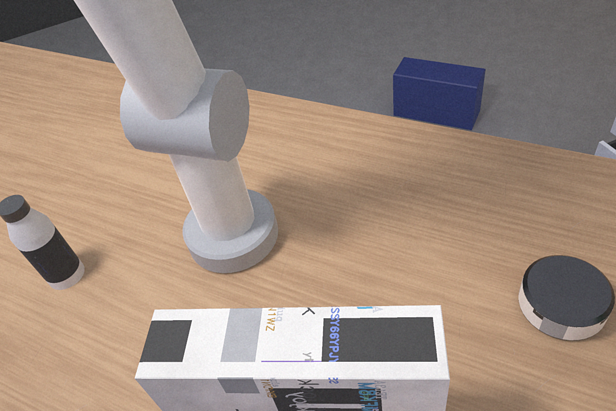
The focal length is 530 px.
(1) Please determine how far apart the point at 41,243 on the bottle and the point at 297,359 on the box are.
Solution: 0.373 m.
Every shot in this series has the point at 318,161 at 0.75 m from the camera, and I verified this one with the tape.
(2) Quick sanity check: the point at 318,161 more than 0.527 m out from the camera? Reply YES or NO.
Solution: YES.
